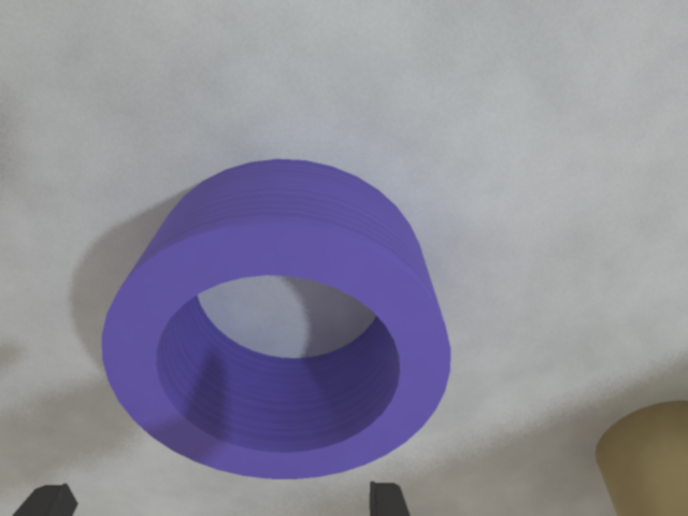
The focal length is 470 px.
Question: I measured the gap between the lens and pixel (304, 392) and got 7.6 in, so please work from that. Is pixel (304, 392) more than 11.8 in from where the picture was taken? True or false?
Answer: false

